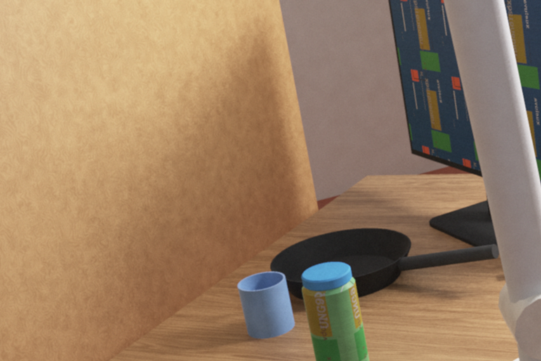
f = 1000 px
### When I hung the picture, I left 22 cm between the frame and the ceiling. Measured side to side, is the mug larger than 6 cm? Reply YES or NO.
YES.

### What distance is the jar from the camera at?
129 cm.

